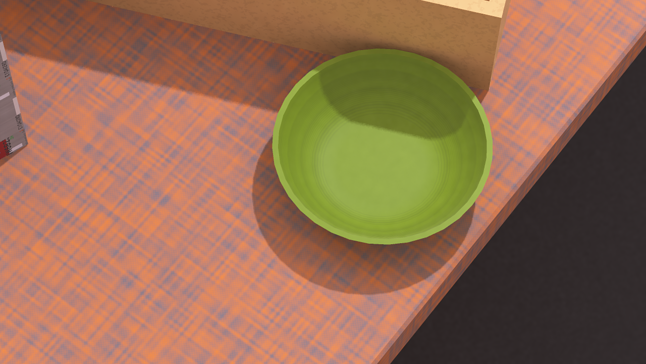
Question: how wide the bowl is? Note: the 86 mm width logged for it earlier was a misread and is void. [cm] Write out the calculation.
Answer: Depth ≈ 104.4 cm
Opposite edges: (272, 141), (492, 152)
Size in pixels = √((492 - 272)² + (152 - 141)²) = 220 px
Focal length ≈ 2040 px
Physical size = depth · size in pixels / focal length = 104.4 · 220 / 2040 = 11.3 cm
